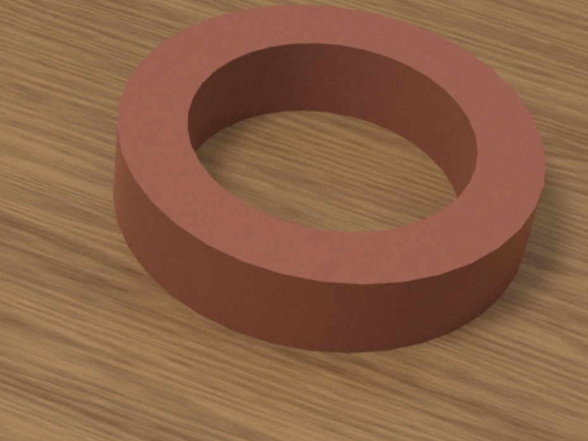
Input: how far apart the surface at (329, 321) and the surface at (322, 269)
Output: 14 mm
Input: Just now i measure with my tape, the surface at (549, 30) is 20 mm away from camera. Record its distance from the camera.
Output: 20 mm can't be right. It looks like about 540 mm.
